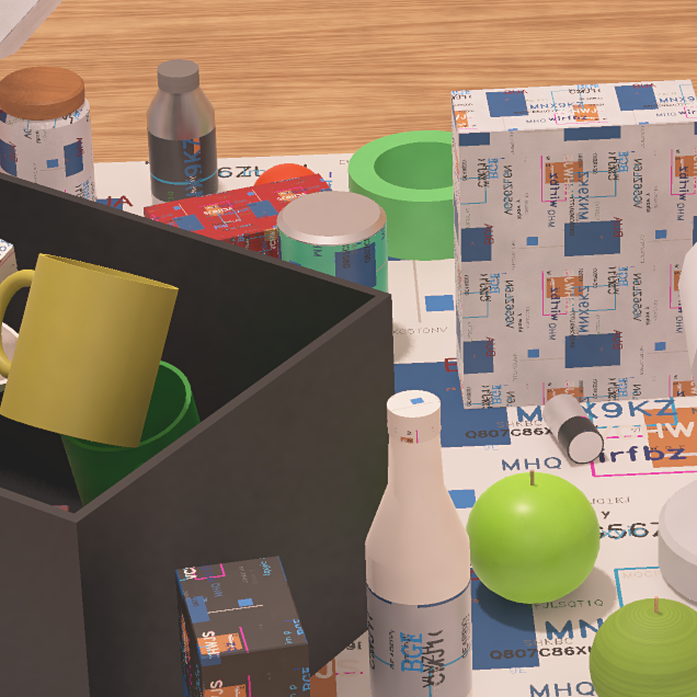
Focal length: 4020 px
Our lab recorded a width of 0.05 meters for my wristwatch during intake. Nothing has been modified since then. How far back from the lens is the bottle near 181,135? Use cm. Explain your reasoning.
True span ≈ 4.9 cm
Edge pixels: (147, 133), (215, 128)
Span in the image = √((215 − 147)² + (133 − 128)²) = 68 px
Distance from the camera = focal length × true span ÷ span in the image = 4020 × 4.9 ÷ 68 = 289.7 cm
